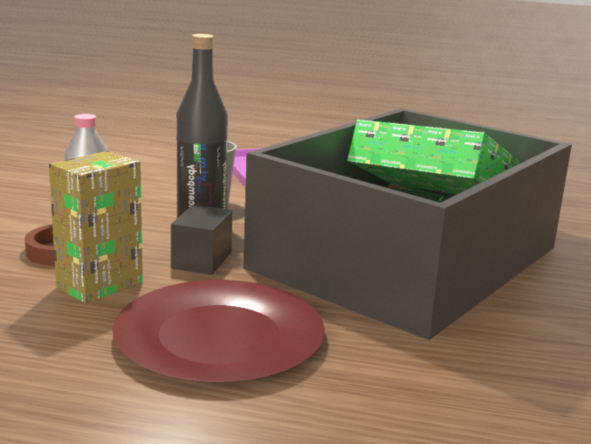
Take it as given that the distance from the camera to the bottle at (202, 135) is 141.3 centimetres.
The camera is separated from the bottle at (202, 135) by 141.3 centimetres.
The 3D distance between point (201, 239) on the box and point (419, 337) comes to 39 centimetres.
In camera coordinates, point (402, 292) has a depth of 117.6 centimetres.
